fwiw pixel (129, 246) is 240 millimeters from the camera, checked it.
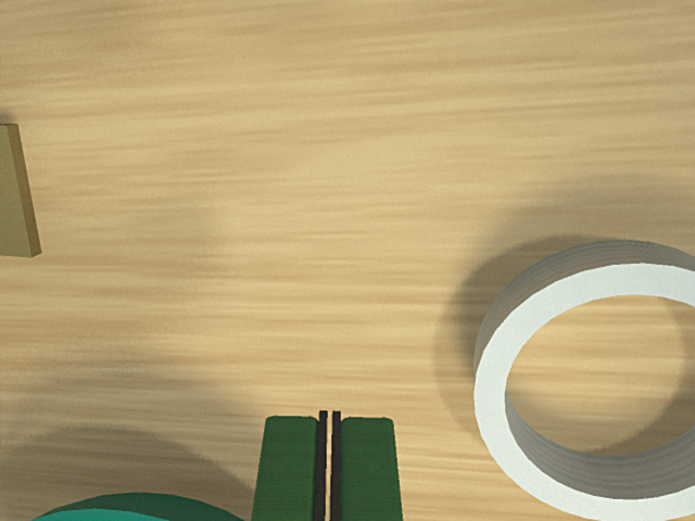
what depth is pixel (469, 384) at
230 millimeters
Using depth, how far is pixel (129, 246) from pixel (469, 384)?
147 millimeters
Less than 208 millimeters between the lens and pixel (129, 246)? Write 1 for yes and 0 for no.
0
